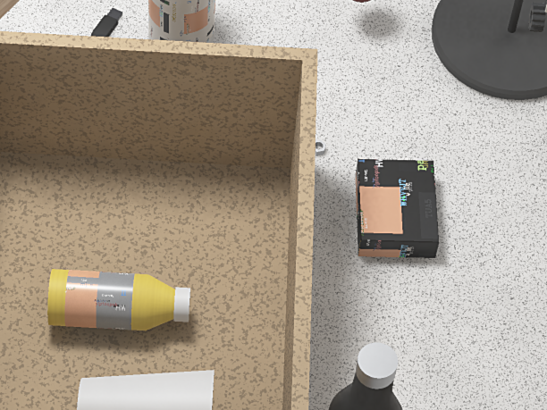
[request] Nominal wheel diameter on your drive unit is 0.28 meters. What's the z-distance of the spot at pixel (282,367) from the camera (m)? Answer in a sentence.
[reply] The depth is 1.6 meters.
